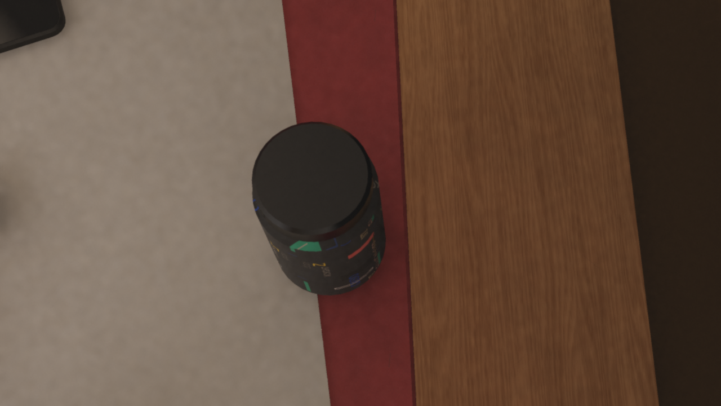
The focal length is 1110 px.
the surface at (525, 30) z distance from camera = 56.6 inches.
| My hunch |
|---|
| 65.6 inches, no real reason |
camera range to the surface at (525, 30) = 56.6 inches.
